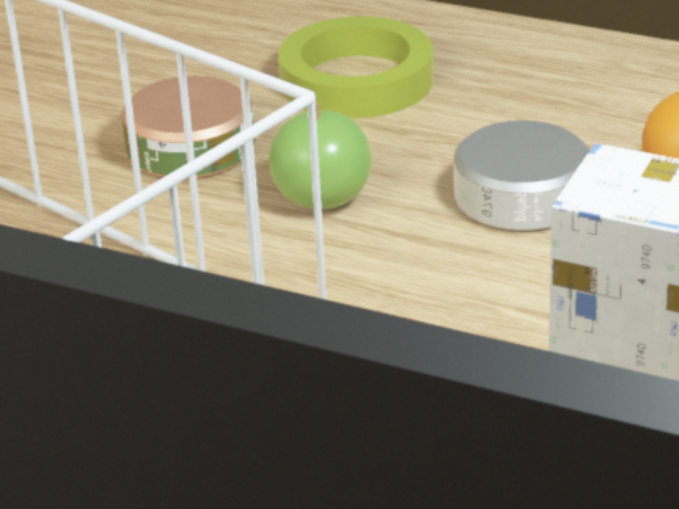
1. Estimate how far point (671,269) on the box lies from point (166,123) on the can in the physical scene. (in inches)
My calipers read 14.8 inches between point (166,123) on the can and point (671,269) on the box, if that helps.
The answer is 14.8 inches.
